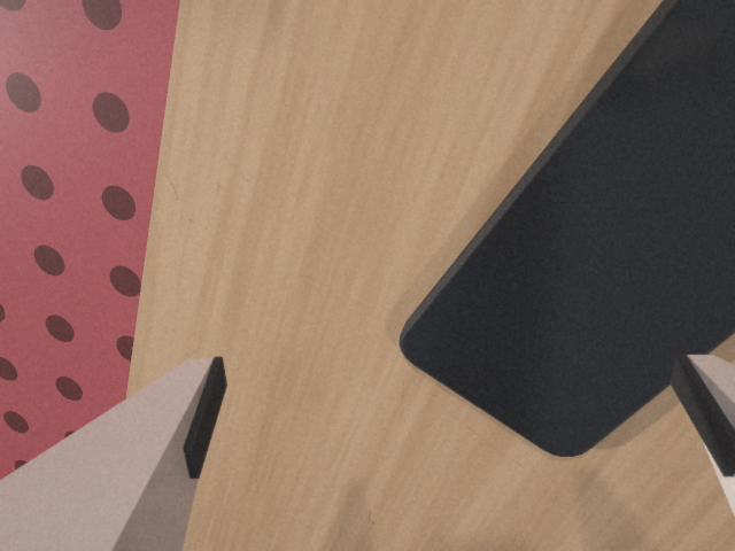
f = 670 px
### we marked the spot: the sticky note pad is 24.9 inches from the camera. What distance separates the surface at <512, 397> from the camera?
9.1 inches

